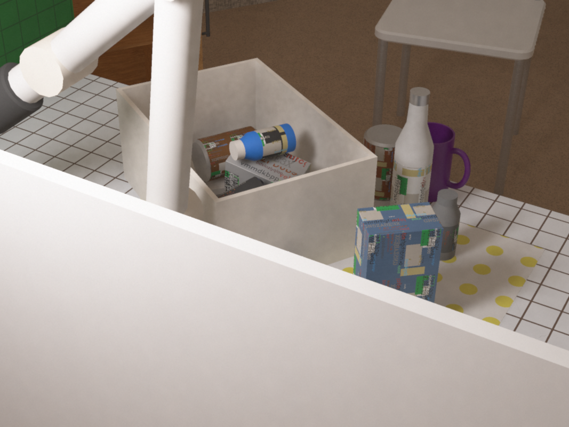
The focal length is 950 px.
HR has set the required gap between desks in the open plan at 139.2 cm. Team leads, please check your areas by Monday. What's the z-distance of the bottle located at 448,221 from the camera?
141.2 cm, roughly.
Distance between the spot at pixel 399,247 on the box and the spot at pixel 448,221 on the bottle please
I get 19.6 cm.
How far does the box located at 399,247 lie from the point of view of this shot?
Roughly 124.4 cm from the viewpoint.
